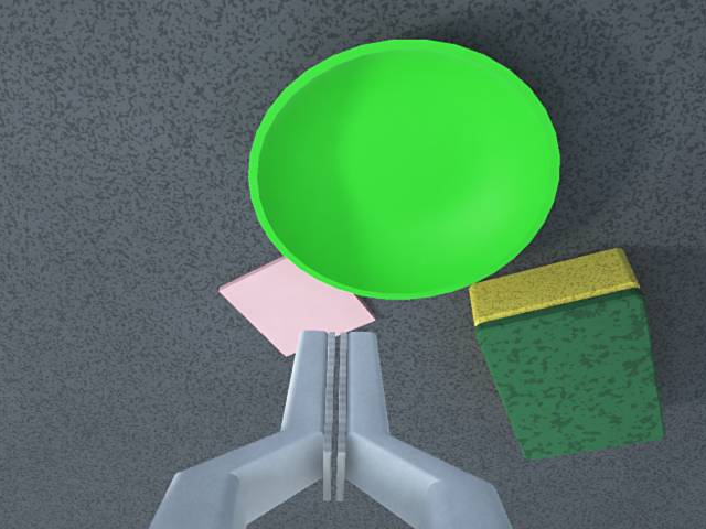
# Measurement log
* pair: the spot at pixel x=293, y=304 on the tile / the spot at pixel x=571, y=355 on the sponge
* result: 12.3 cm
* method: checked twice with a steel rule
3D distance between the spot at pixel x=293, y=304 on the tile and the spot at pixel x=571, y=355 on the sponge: 12.3 cm.
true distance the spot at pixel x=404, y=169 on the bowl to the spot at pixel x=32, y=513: 38.8 cm.
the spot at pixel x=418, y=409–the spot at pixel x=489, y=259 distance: 13.1 cm.
